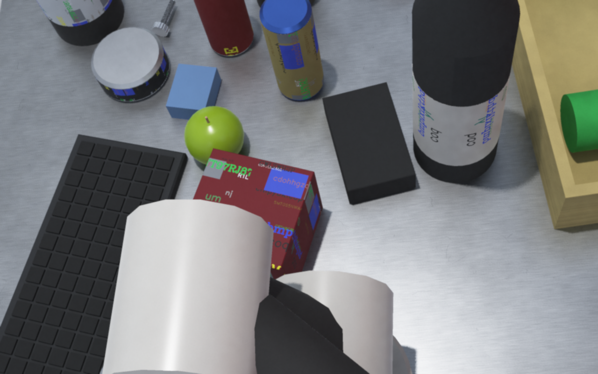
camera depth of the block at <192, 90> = 37.7 inches.
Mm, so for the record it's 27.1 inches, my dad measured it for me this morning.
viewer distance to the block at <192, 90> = 27.1 inches.
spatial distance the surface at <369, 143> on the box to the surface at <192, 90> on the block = 6 inches.
